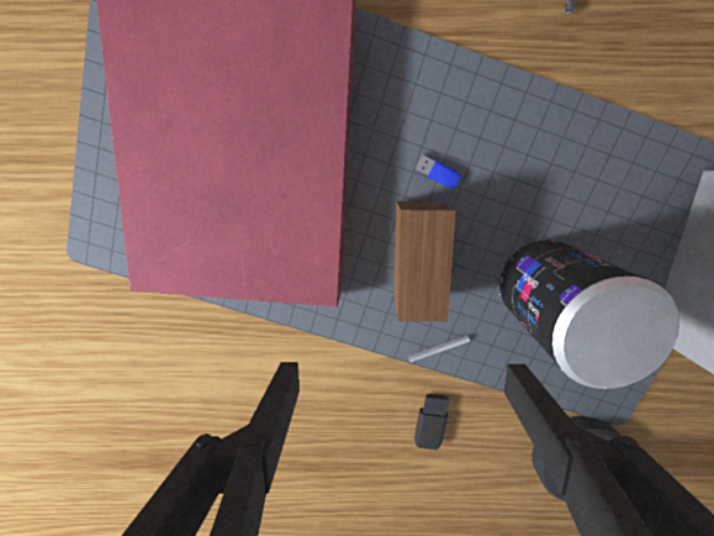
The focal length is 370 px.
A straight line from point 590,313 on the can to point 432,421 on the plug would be 0.198 m long.
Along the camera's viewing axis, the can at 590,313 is 0.207 m out.
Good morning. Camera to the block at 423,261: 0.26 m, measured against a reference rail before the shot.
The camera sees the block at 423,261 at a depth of 0.26 m.
